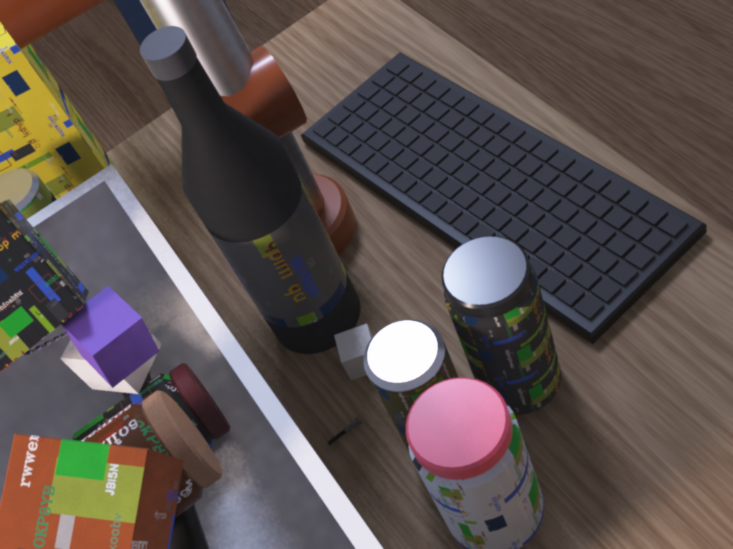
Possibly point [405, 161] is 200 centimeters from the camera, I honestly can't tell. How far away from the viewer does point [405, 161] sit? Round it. about 92 centimeters
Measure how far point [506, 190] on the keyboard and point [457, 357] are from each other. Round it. about 15 centimeters
